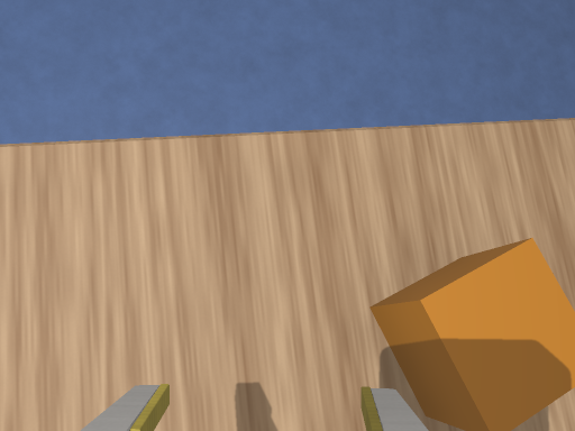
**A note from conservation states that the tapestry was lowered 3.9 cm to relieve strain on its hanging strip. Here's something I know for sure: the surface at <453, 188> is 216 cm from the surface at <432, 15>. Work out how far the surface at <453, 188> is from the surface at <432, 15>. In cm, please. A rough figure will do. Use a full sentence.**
The distance from the surface at <453, 188> to the surface at <432, 15> is 216 cm.

